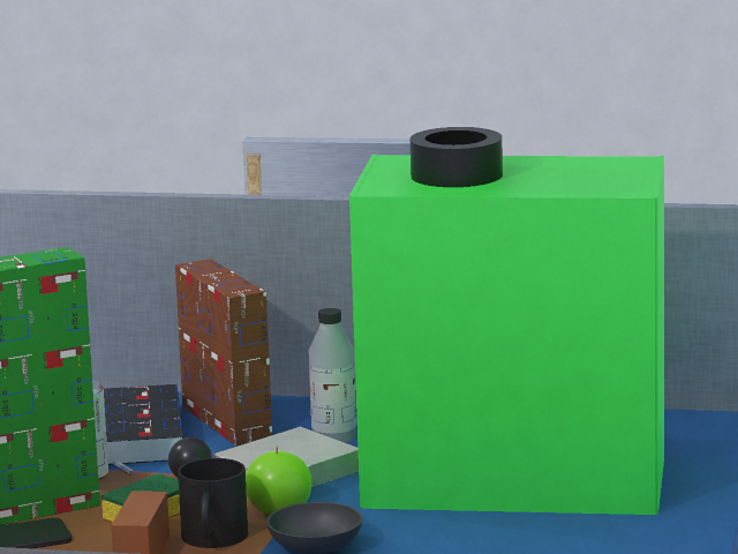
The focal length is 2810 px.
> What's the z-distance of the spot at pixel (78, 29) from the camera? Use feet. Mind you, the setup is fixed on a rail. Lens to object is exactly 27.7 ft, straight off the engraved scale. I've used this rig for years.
27.7
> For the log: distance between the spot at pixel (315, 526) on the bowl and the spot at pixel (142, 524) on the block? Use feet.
0.9
